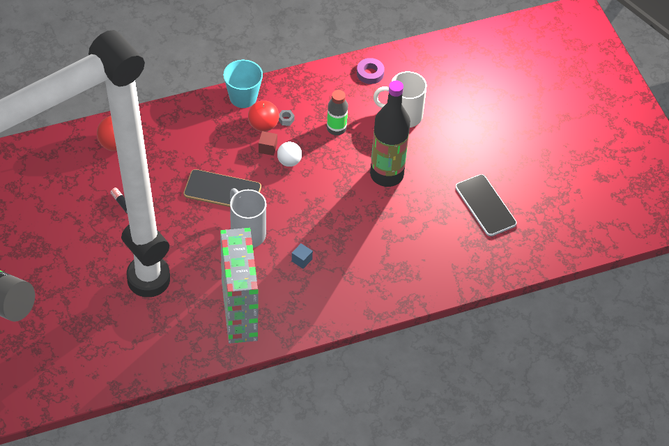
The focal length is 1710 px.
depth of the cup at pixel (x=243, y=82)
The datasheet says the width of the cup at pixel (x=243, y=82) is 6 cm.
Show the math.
Real size ≈ 6.0 cm (given)
Edge pixels: (226, 83), (260, 83)
Size in the image = 260 - 226 = 34 px
Depth = focal length * real size / size in the image = 1710 * 6.0 / 34 = 301.8 cm
